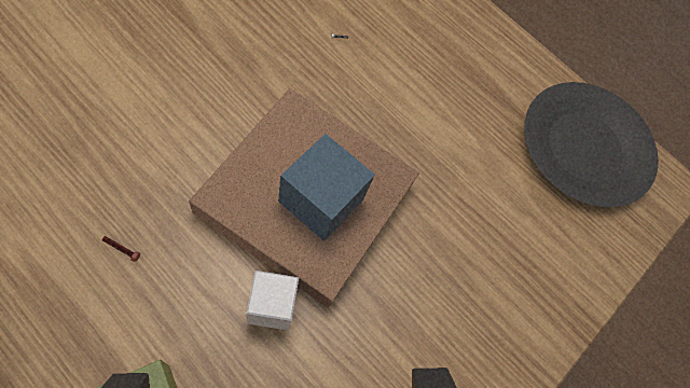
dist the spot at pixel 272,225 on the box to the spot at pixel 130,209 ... 5 in
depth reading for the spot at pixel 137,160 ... 19.1 in
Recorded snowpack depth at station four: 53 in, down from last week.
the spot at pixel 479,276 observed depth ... 19.3 in
